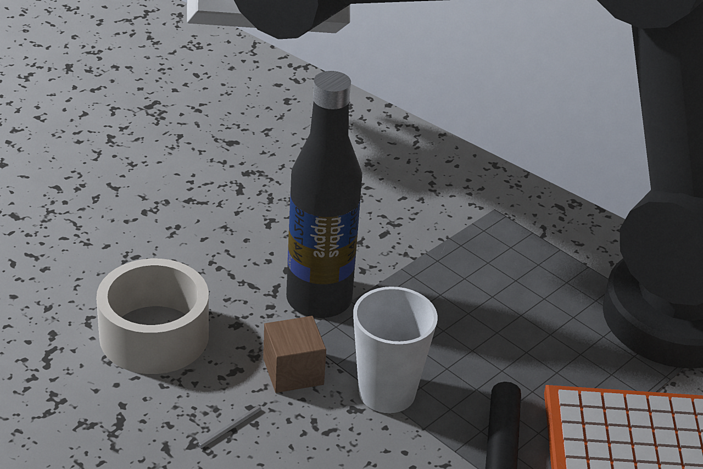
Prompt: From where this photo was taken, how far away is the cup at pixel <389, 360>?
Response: About 1143 mm.

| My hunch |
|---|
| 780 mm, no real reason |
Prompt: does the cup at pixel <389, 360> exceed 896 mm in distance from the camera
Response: Yes.

